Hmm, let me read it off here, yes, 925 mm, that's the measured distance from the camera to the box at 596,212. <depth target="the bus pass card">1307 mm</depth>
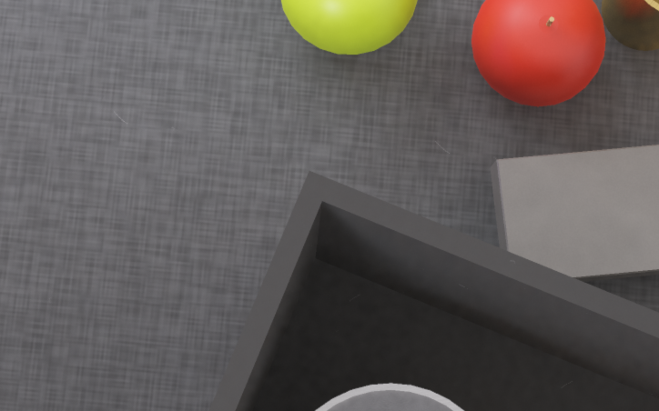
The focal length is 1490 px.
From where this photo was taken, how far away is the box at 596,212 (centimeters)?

92.5

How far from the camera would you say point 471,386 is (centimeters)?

93.7

